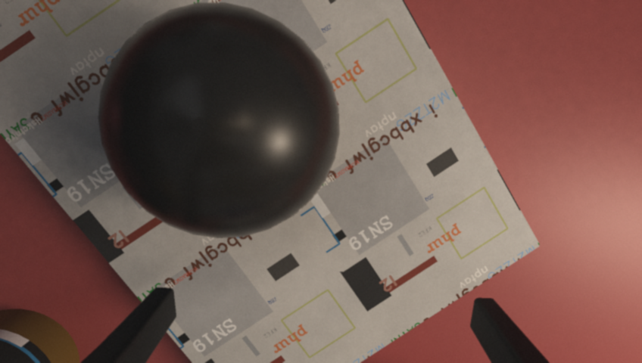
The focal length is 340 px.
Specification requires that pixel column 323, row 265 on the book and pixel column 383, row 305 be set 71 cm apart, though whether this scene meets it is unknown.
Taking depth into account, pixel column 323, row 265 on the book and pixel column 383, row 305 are 3.3 cm apart.
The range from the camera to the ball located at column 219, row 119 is 7.2 cm.
